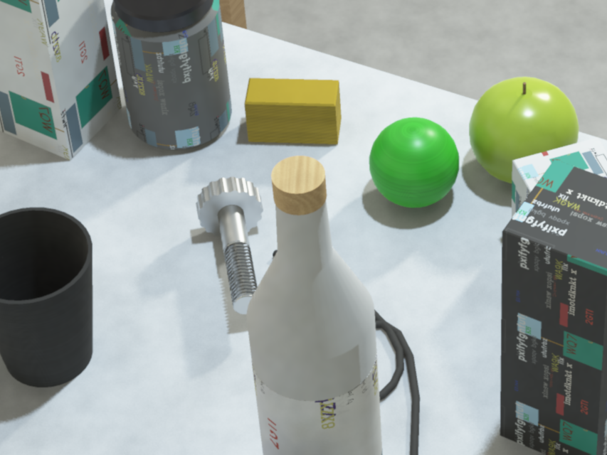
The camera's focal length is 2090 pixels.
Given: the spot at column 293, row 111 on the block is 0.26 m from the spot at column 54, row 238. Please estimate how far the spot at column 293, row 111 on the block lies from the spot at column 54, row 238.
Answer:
0.26 m
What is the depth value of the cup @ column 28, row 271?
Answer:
1.61 m
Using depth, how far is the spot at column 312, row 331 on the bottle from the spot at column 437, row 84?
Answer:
2.06 m
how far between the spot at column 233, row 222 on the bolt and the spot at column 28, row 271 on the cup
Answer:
0.17 m
